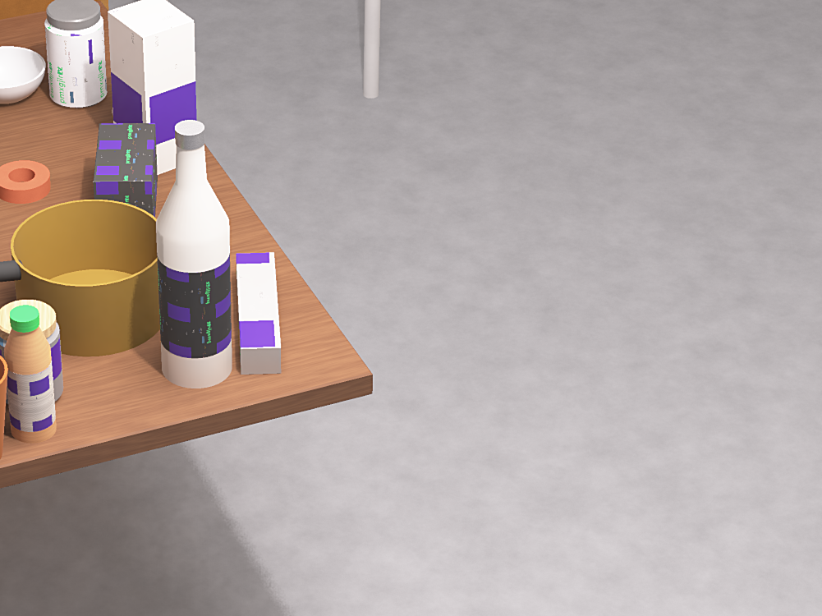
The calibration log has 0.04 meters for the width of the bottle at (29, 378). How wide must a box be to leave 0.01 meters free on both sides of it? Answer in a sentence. Going by the figure you gave, it's 0.06 meters.
